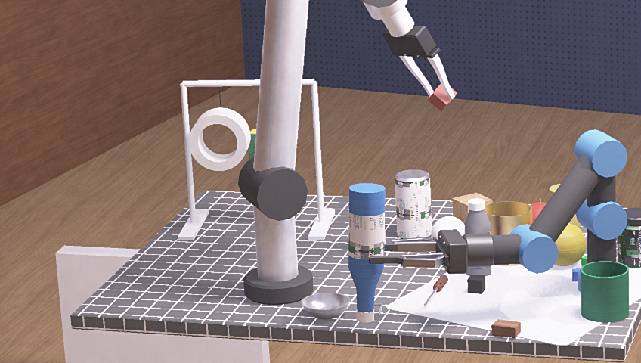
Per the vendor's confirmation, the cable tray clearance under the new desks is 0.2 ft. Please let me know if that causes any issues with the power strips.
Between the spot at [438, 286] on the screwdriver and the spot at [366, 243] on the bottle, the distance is 0.9 ft.
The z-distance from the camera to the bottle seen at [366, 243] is 12.3 ft.
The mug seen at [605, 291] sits 12.4 ft from the camera.
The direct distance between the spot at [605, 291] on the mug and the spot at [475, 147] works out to 11.4 ft.
